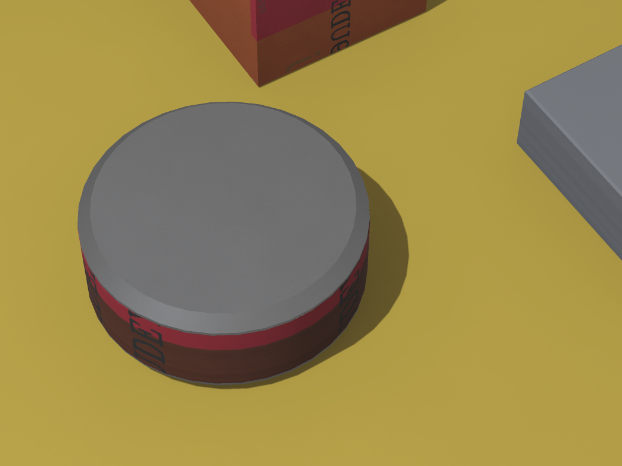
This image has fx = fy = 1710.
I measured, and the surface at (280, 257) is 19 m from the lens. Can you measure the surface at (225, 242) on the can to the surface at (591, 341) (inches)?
About 4.5 in
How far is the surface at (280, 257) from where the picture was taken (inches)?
That 19 m doesn't fit this picture. I'd estimate 19 in.
